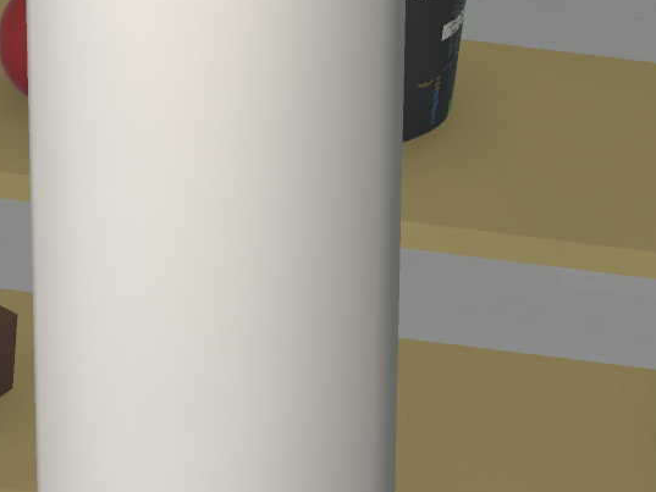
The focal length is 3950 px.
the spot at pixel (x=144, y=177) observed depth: 0.653 m
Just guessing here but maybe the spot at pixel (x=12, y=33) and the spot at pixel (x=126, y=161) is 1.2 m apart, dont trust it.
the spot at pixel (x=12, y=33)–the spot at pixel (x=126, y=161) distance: 1.231 m
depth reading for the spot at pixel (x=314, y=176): 0.657 m
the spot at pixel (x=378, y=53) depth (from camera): 0.659 m
